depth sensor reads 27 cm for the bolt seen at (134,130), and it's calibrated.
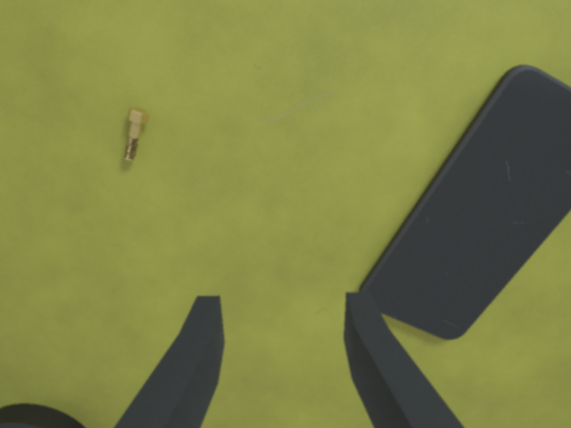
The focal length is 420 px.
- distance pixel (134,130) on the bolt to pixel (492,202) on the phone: 24 cm.
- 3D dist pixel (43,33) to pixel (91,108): 5 cm.
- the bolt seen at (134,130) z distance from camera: 27 cm.
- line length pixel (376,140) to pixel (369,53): 5 cm.
